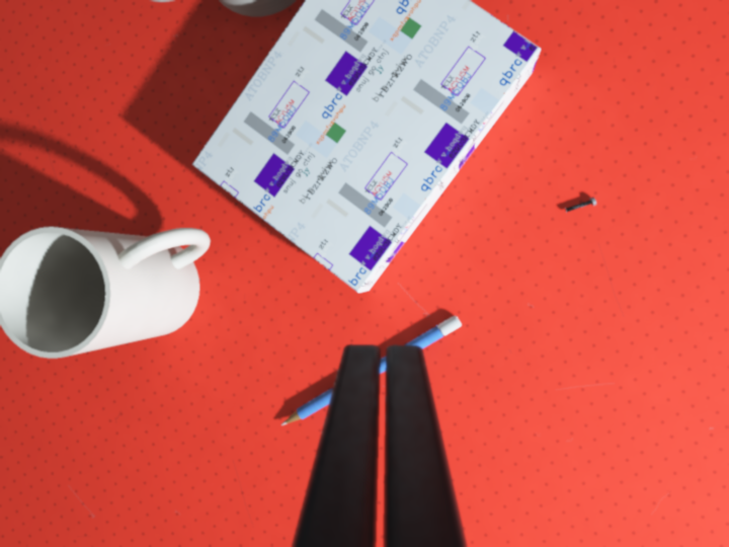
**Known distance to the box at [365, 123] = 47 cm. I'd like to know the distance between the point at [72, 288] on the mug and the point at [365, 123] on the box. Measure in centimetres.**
Straight line: 28 cm.

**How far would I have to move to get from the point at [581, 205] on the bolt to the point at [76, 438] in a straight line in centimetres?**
I get 50 cm.

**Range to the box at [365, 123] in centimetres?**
Based on your figure, 47 cm.

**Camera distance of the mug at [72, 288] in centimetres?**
The camera is 51 cm from the mug at [72, 288].

